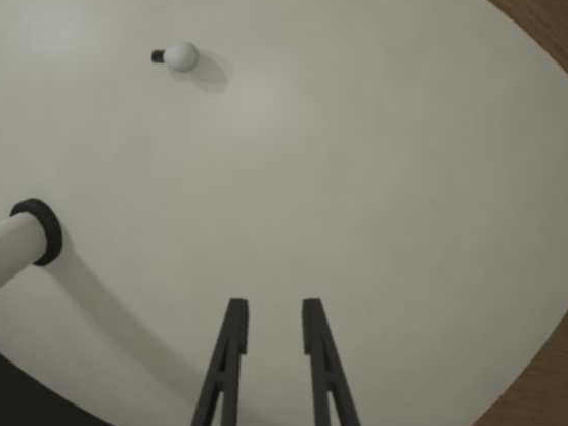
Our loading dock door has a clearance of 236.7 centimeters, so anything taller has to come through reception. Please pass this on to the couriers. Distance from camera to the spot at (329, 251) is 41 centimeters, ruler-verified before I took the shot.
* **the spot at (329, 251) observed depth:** 41 centimeters
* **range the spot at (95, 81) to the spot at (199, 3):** 16.7 centimeters
